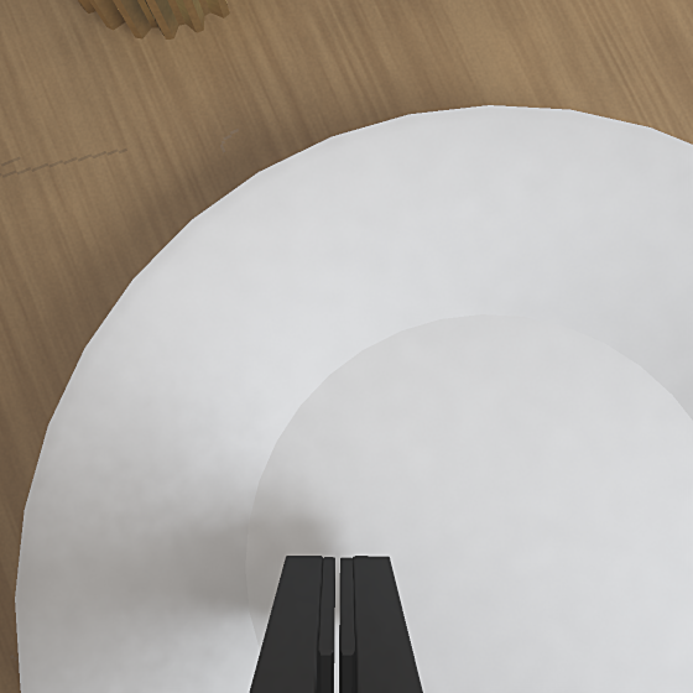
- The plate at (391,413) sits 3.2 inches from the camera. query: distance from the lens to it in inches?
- 3.2 inches.
